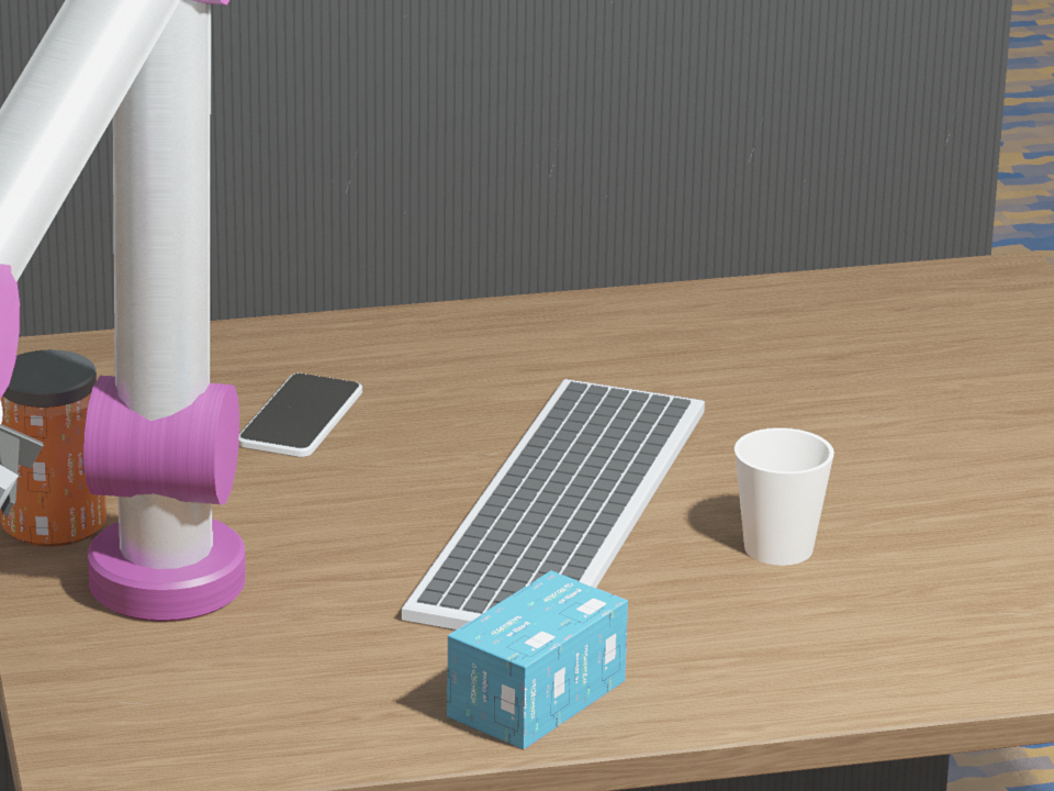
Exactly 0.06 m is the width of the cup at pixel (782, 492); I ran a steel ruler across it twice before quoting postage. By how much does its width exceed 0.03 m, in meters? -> Going by the figure you gave, it's 0.03 m.
